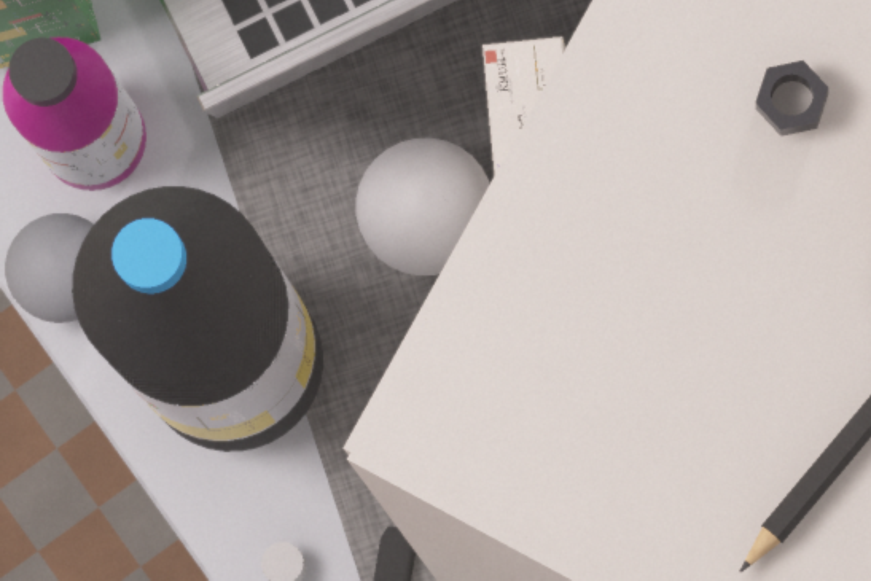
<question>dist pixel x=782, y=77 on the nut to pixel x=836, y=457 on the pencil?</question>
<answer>~0.15 m.</answer>
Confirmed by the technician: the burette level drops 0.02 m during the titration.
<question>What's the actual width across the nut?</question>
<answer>~0.03 m.</answer>
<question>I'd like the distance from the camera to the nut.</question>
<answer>~2.06 m.</answer>
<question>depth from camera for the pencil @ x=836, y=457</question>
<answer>~2.03 m.</answer>
